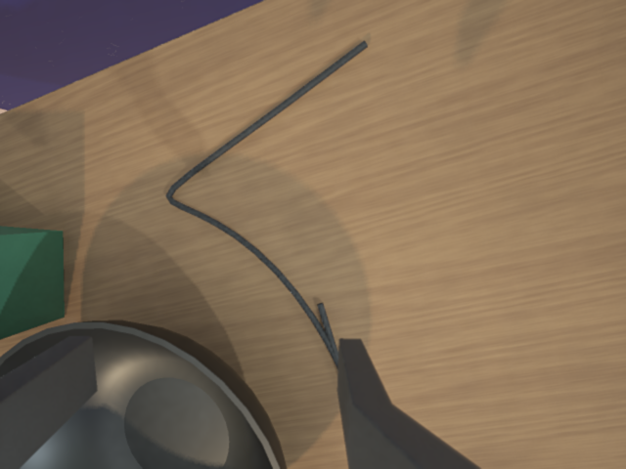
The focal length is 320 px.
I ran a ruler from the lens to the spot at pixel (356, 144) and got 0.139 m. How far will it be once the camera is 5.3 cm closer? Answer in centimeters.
8.6 cm
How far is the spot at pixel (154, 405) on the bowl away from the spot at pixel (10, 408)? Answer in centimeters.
12.8 cm
